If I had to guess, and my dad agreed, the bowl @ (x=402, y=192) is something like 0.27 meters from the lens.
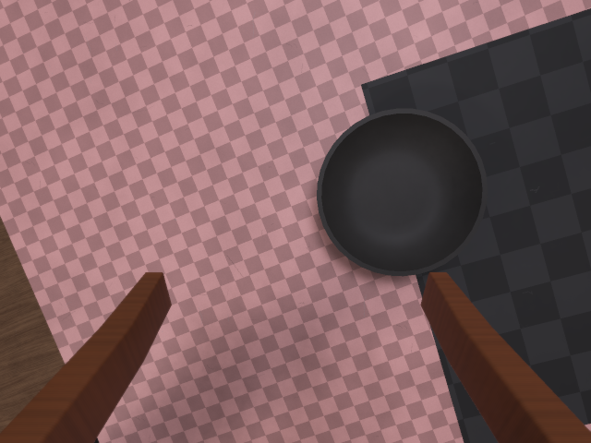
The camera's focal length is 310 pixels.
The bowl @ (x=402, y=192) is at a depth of 0.205 meters.
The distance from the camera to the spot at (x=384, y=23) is 0.203 meters.
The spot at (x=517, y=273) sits 0.207 meters from the camera.
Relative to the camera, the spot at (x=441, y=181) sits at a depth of 0.201 meters.
